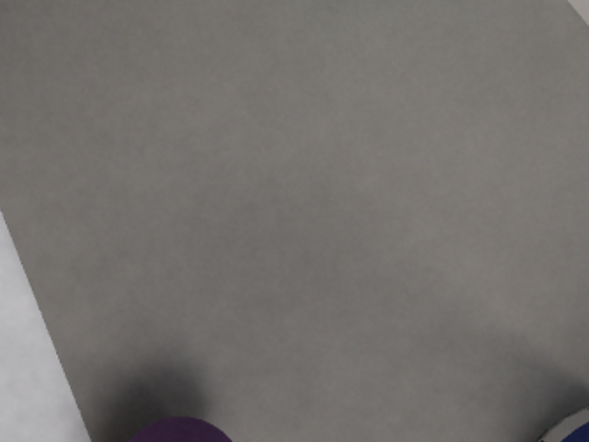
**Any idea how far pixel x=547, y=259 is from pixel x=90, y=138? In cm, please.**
About 19cm.

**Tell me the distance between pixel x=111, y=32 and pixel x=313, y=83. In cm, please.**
About 6.9cm.

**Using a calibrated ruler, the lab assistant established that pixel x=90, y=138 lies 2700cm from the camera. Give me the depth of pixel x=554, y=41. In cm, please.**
About 30.1cm.

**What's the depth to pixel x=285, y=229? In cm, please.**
About 27.3cm.

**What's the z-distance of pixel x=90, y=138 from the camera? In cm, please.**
It looks closer to 23.2cm, so I'd double-check that 2700cm.

